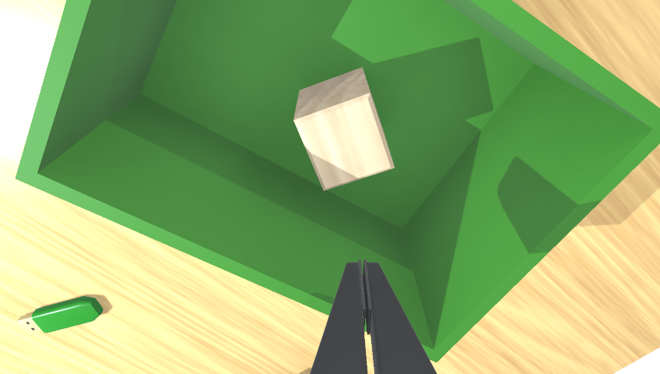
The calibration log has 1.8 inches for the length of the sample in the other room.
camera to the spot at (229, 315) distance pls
10.9 inches from the camera.
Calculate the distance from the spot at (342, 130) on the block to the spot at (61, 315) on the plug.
Somewhere around 8.5 inches.
